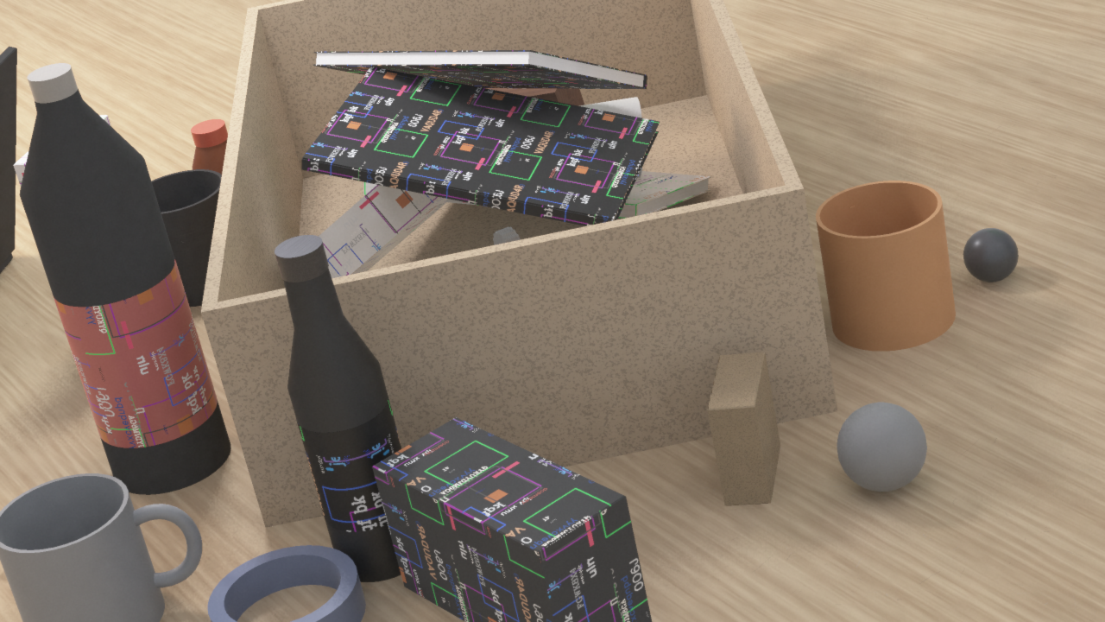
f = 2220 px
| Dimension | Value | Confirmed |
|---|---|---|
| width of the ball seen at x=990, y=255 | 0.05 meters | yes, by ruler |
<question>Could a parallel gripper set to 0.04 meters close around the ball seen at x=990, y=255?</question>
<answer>No.</answer>
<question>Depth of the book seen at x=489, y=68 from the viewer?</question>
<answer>Around 2.18 meters.</answer>
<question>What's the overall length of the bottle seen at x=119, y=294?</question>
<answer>Around 0.41 meters.</answer>
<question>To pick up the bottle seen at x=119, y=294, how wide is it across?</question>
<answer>Around 0.11 meters.</answer>
